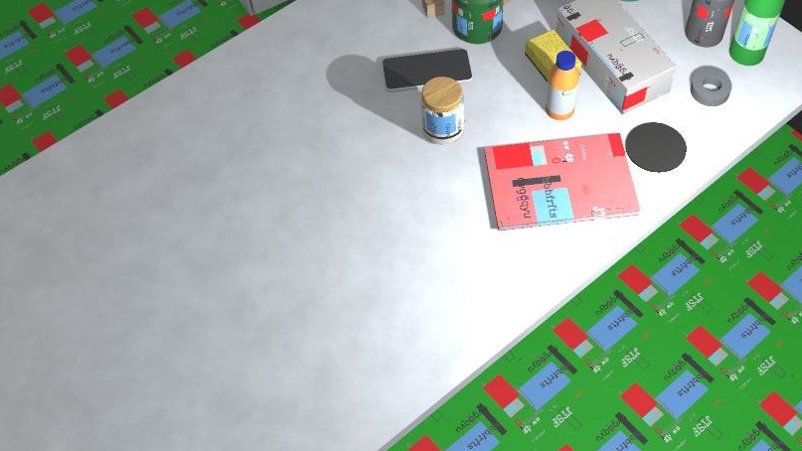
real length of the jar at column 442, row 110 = 0.11 meters.
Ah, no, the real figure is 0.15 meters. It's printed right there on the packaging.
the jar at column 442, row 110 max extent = 0.15 meters.
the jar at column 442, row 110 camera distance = 2.16 meters.
